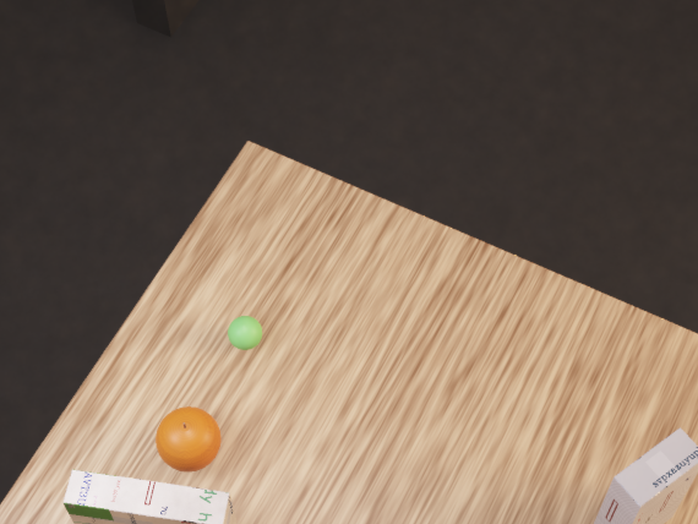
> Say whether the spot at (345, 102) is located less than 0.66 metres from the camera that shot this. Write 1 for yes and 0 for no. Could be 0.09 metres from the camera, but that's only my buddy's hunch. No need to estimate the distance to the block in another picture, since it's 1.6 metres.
0
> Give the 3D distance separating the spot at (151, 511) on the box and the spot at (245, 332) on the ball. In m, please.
approx. 0.25 metres
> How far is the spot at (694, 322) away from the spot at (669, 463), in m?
approx. 1.32 metres
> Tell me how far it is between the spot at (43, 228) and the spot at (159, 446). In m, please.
approx. 1.33 metres
